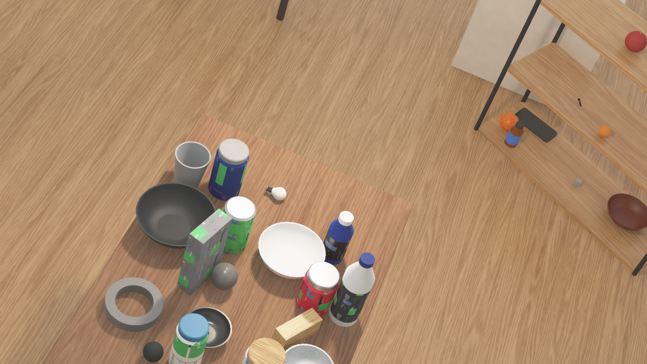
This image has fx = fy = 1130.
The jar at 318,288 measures 7 cm across.
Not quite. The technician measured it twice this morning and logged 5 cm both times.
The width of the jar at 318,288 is 5 cm.
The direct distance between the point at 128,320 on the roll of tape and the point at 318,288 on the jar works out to 27 cm.
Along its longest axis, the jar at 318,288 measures 7 cm.
